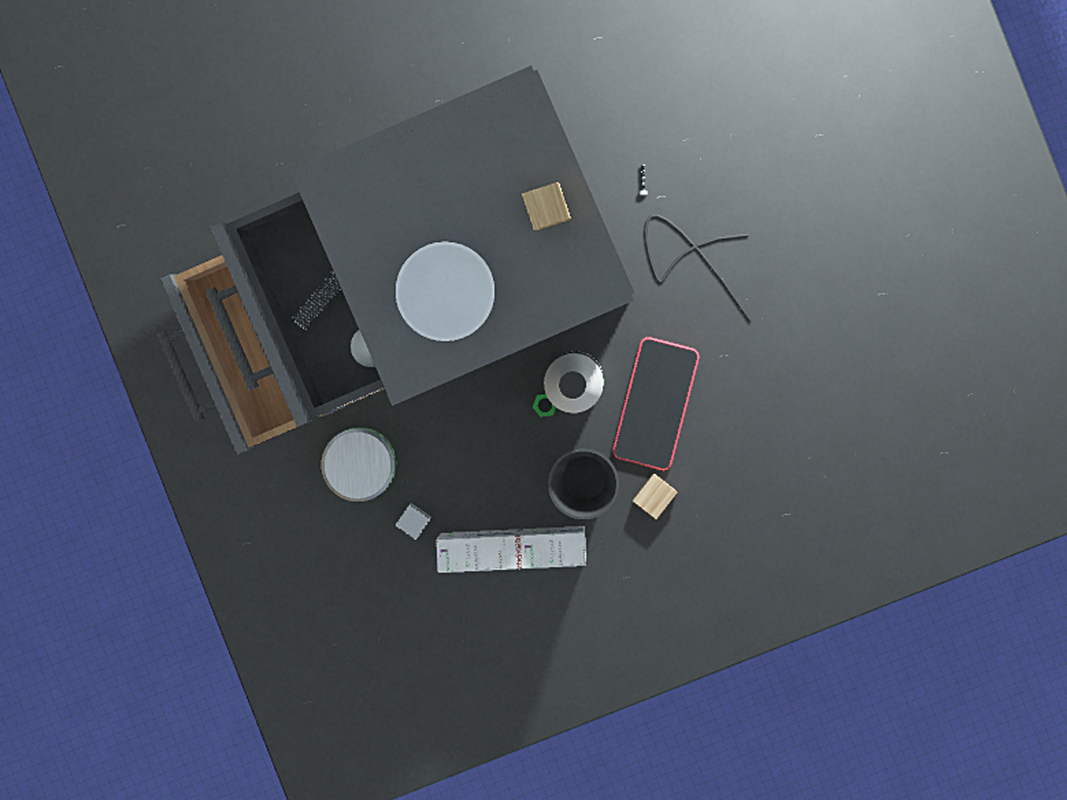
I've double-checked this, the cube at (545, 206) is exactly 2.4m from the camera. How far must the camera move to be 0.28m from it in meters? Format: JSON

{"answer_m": 2.12}

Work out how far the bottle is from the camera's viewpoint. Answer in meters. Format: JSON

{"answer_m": 2.81}

